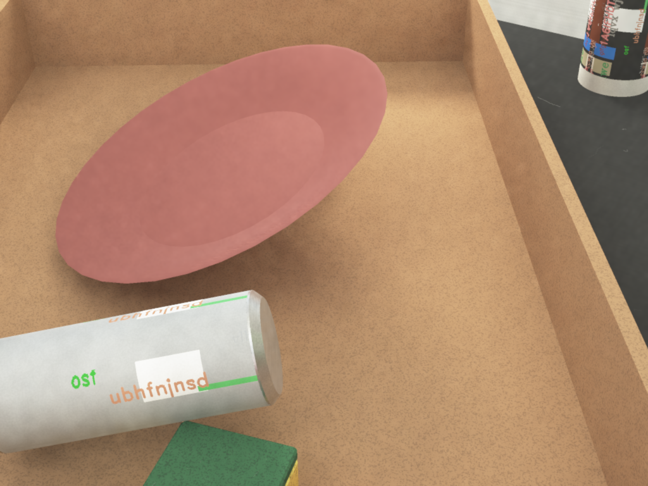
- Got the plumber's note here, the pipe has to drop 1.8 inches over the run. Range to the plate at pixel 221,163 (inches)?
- Roughly 23 inches.
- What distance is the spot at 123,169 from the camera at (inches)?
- Its depth is about 24.1 inches.
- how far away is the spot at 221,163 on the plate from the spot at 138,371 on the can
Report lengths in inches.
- 9 inches
